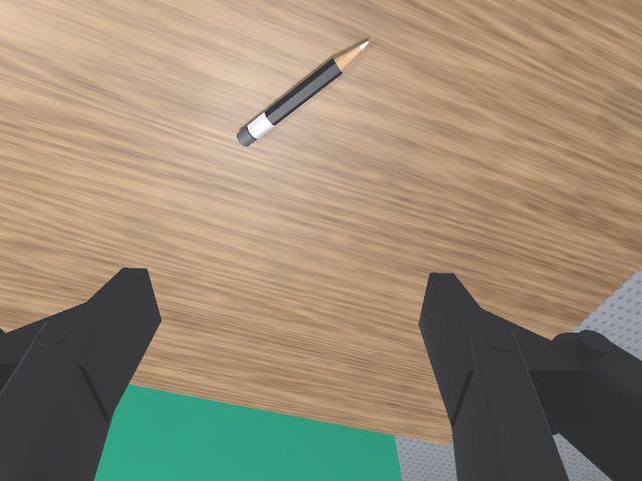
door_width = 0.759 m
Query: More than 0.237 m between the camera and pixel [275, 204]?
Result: Yes.
